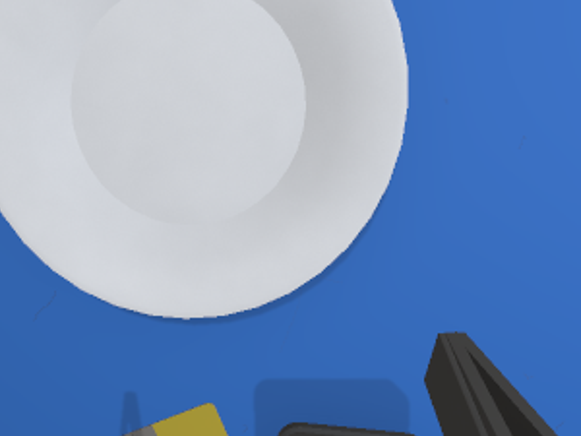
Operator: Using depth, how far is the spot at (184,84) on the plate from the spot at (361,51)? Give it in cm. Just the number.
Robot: 7
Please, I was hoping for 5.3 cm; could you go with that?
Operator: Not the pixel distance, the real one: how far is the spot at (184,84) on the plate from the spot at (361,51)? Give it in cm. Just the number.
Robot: 7
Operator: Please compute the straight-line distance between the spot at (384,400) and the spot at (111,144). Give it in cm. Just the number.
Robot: 16.5
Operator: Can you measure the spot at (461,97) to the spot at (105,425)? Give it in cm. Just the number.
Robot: 21.1
